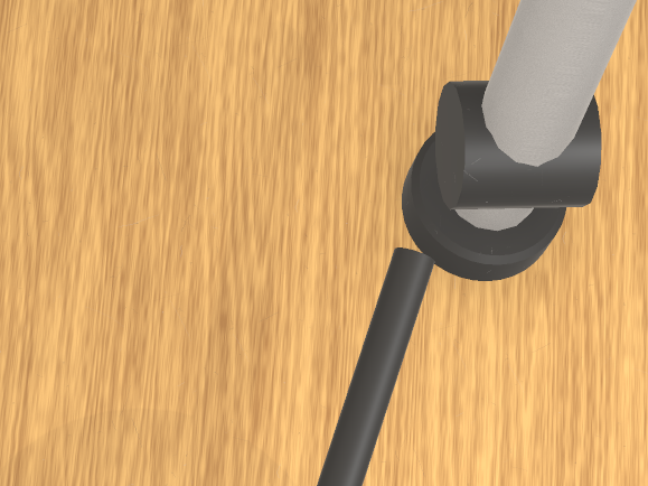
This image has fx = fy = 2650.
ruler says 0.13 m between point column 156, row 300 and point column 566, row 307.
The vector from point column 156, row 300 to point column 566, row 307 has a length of 0.13 m.
